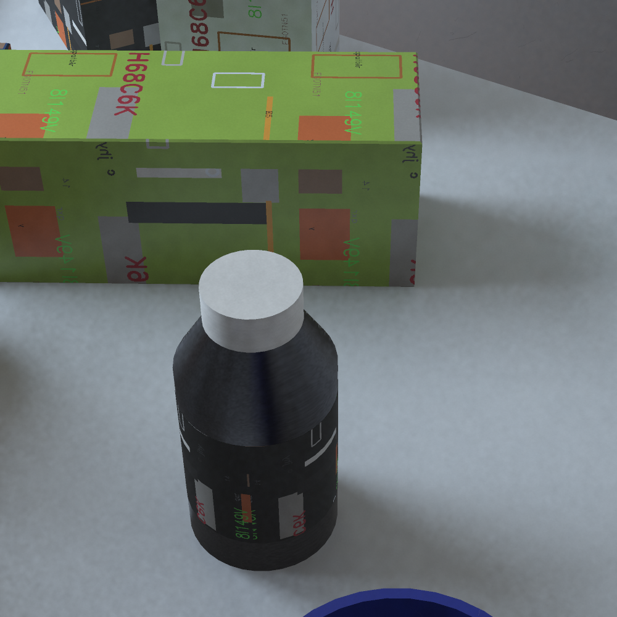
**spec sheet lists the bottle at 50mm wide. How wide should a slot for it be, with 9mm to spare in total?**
59mm

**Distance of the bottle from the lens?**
394mm

